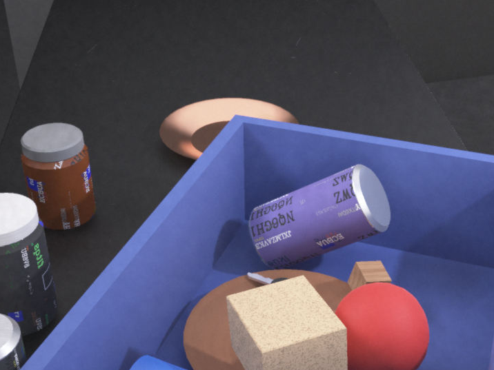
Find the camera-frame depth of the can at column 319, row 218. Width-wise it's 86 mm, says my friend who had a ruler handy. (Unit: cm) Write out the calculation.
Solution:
Real span ≈ 8.6 cm, as given
Edges: (305, 186), (331, 251)
Span in the image = √((331 - 305)² + (251 - 186)²) = 70 px
Focal length ≈ 800 px
Depth = focal length × real span / span in the image = 800 × 8.6 / 70 = 98.3 cm
